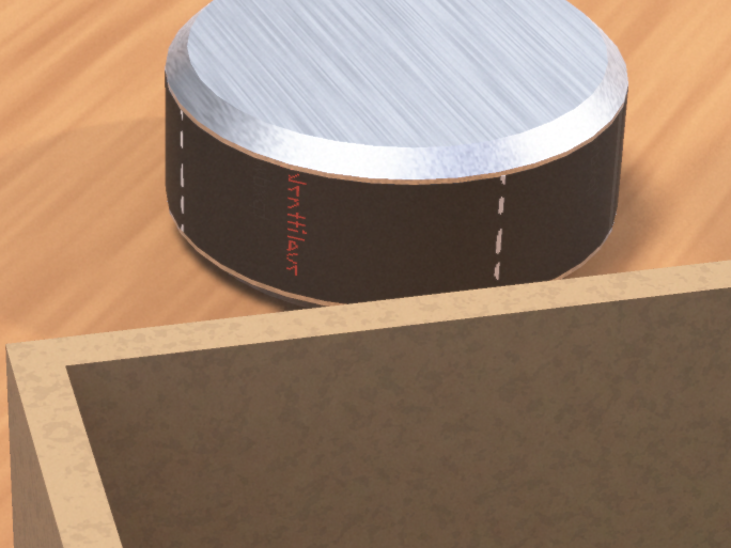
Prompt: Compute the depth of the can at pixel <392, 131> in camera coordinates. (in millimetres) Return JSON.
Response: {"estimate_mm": 478}

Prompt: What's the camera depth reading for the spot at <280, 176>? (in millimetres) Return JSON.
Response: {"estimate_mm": 478}

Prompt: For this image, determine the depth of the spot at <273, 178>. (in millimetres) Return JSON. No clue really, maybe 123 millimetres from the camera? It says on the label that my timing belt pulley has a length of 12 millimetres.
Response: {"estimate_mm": 479}

